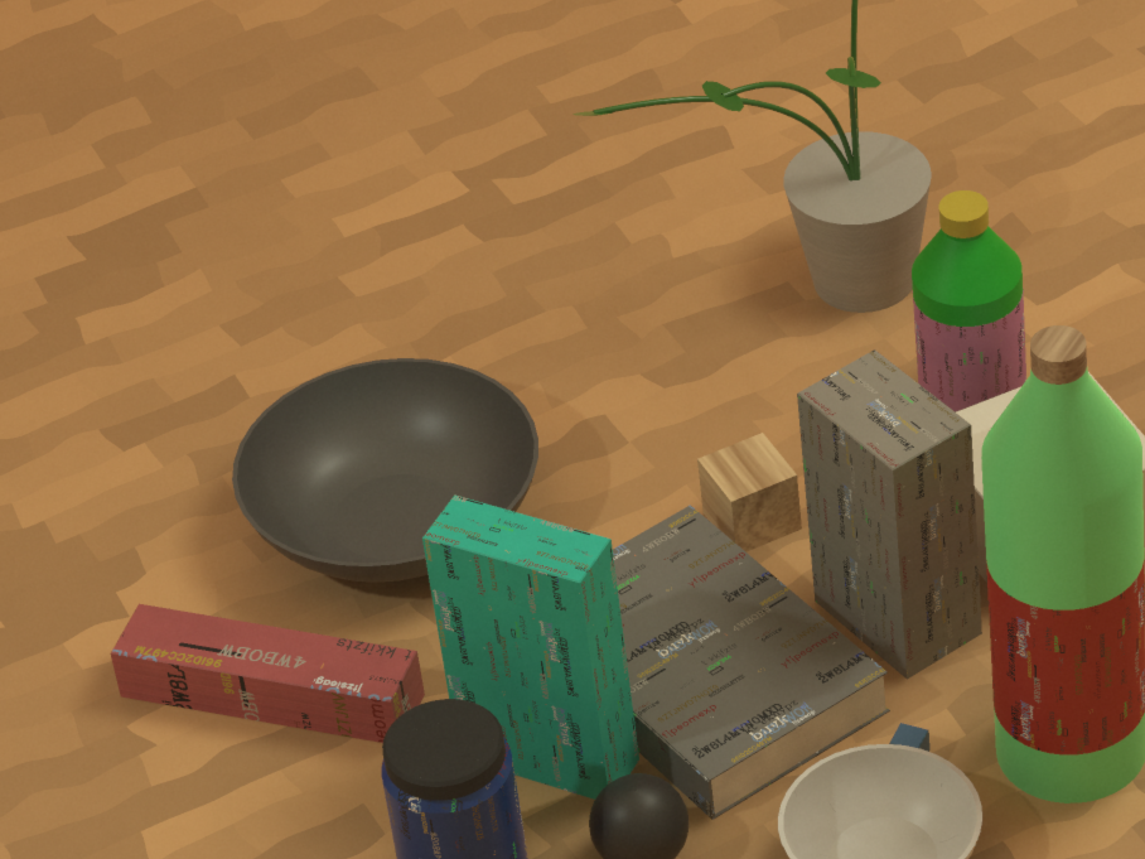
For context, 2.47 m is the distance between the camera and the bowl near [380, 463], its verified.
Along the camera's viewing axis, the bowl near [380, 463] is 2.47 m out.
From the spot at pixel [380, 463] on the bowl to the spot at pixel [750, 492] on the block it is 0.23 m.
